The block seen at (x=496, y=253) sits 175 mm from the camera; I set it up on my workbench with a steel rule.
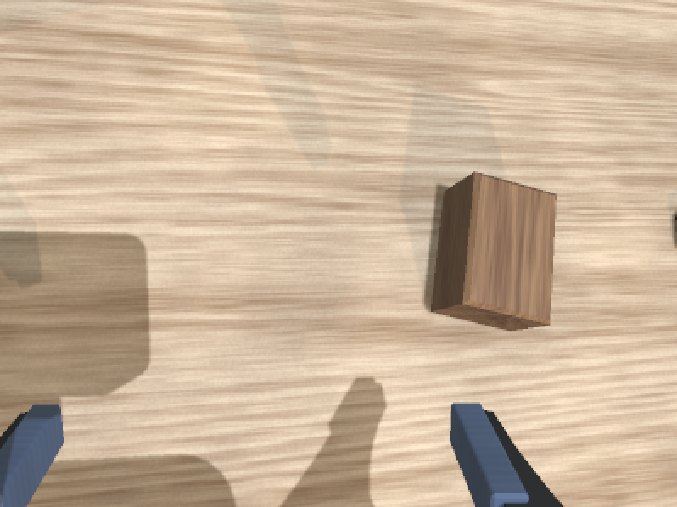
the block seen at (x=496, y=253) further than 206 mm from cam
no
